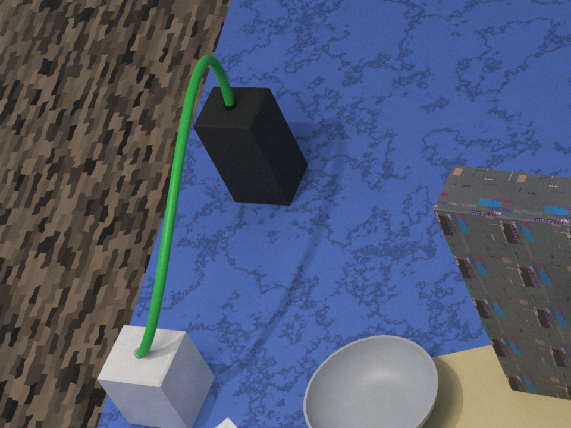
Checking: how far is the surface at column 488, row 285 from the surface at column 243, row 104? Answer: about 0.47 meters
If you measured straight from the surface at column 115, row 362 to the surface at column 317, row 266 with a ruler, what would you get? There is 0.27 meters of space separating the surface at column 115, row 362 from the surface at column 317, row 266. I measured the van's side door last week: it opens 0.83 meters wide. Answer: 0.27 meters
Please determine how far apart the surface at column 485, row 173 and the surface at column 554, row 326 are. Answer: about 0.17 meters
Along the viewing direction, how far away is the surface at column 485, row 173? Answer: about 1.62 meters
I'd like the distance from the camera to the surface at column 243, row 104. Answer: about 2.04 meters
